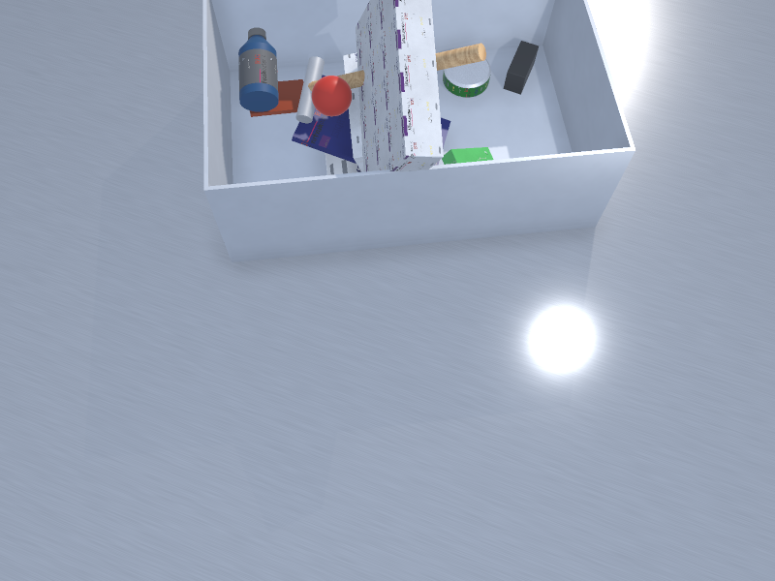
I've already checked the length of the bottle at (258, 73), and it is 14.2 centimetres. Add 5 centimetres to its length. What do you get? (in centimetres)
19.2
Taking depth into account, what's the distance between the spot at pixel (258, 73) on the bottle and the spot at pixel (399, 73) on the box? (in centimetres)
29.7
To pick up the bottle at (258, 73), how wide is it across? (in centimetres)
5.8
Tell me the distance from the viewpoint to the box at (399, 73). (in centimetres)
99.8
